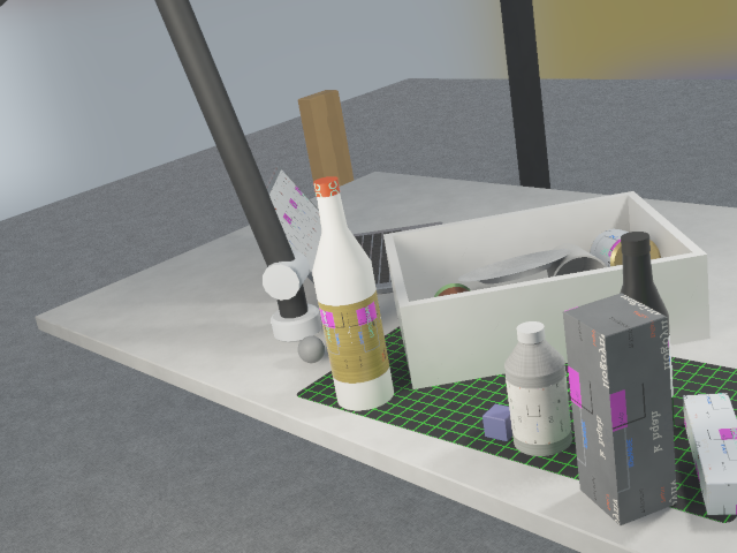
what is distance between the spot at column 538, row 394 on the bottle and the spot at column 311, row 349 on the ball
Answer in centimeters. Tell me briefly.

Roughly 42.3 cm in a straight line.

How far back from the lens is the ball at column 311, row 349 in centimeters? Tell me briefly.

About 136.4 cm from the camera.

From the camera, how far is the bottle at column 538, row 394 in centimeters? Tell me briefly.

The camera is 103.8 cm from the bottle at column 538, row 394.

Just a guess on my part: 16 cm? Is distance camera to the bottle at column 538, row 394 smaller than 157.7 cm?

Yes

